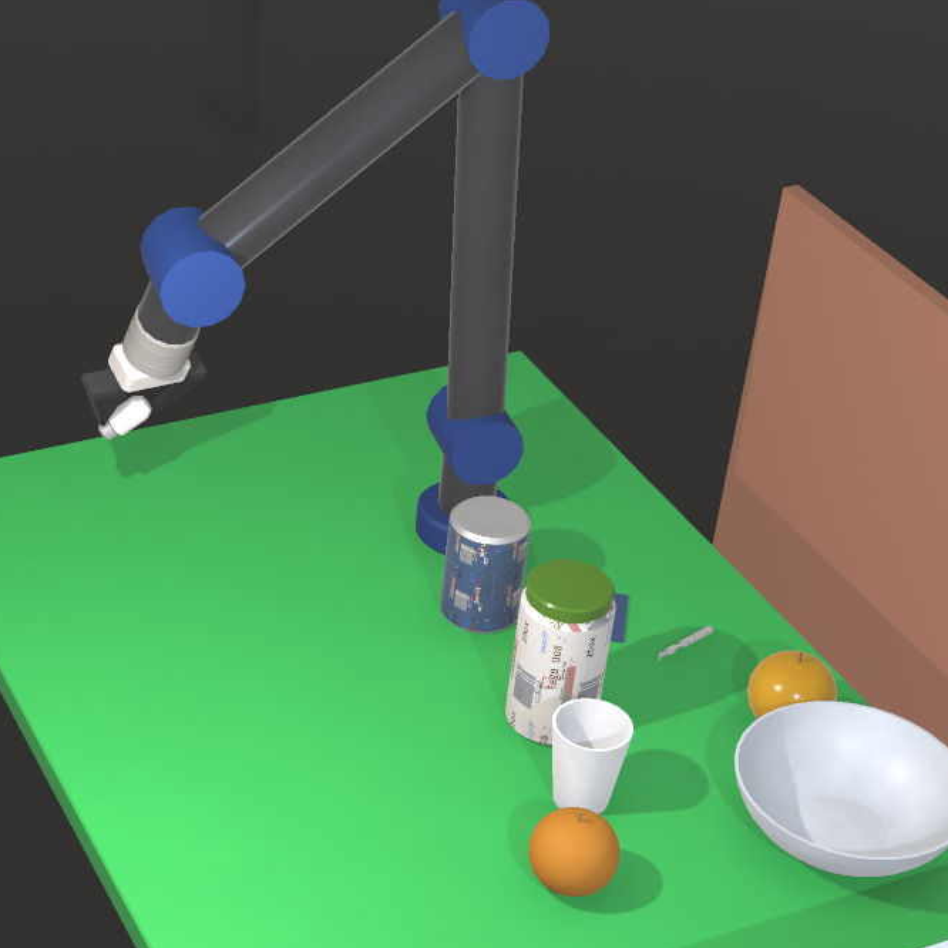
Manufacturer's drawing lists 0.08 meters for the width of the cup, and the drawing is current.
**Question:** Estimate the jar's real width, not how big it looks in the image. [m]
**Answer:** 0.11 meters

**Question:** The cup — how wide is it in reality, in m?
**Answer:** 0.08 meters

